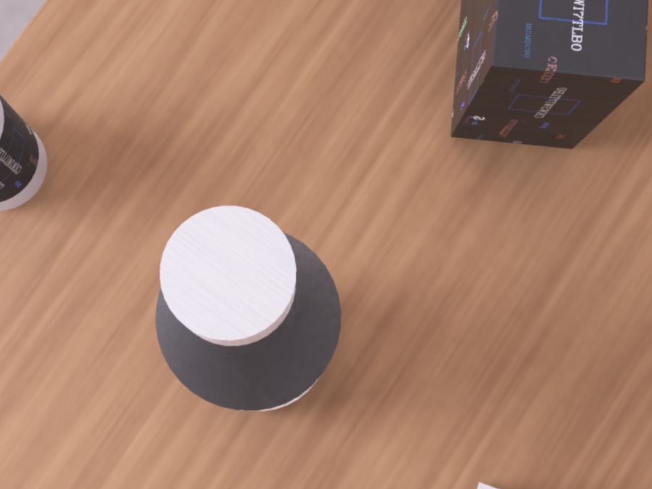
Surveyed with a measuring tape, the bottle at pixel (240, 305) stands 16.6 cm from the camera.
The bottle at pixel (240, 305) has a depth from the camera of 16.6 cm.
